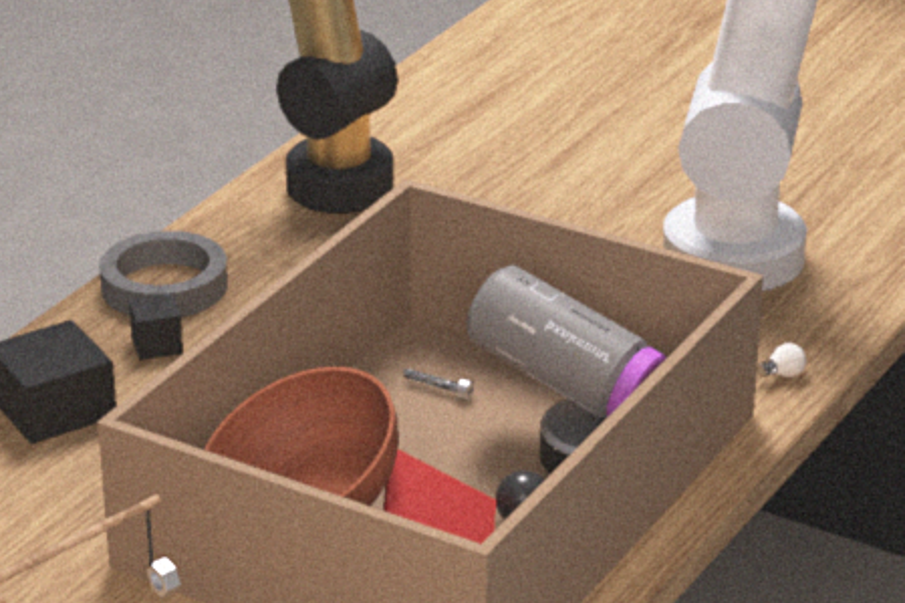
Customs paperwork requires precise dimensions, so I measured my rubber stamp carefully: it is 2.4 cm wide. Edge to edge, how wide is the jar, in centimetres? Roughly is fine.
6 cm
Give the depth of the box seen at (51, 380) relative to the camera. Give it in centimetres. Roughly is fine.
203 cm
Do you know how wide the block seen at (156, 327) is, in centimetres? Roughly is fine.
4 cm
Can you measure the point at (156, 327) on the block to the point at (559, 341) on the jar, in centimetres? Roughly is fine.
35 cm
